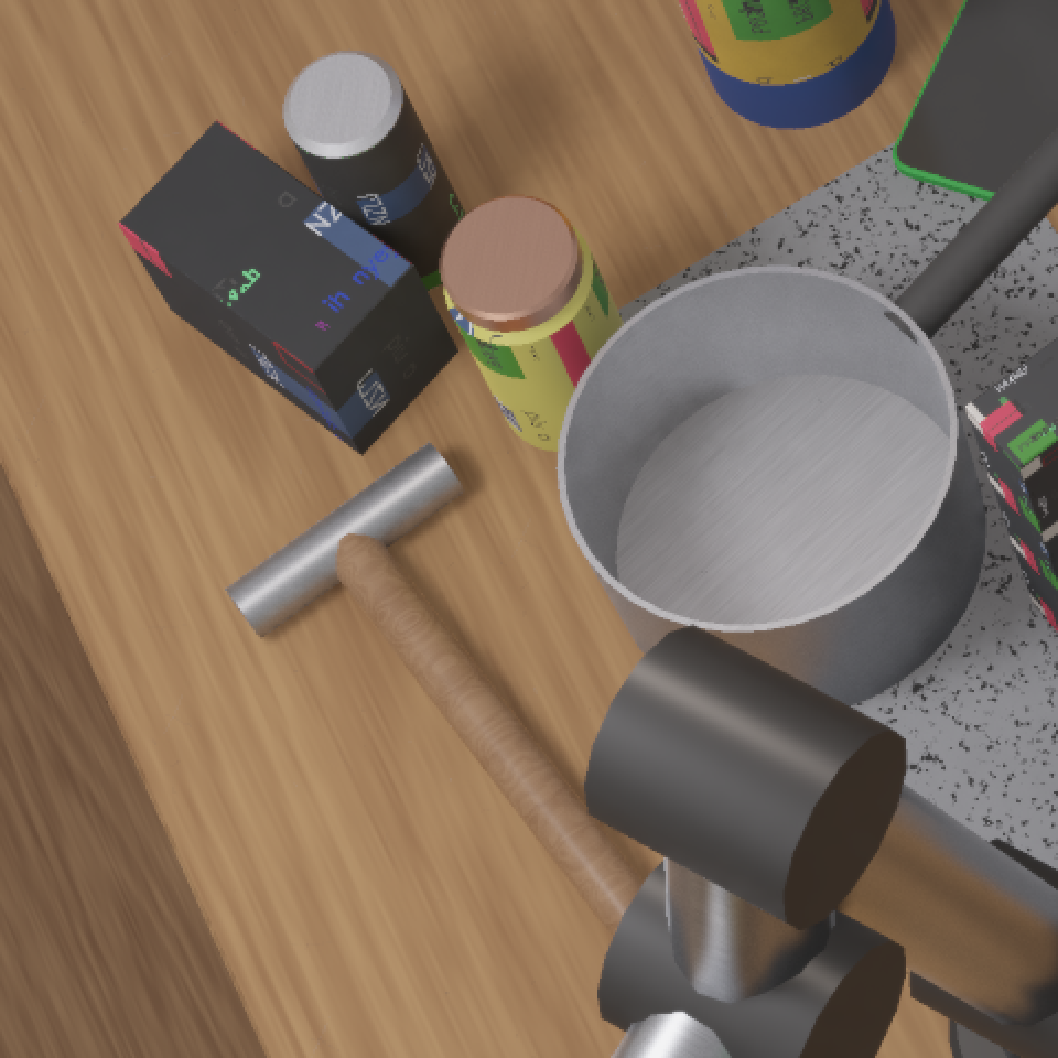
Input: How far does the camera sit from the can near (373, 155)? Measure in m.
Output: 2.3 metres, roughly.
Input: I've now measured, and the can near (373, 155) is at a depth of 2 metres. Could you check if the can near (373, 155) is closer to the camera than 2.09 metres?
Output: Yes
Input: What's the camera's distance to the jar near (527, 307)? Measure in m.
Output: It's 1.95 metres away.
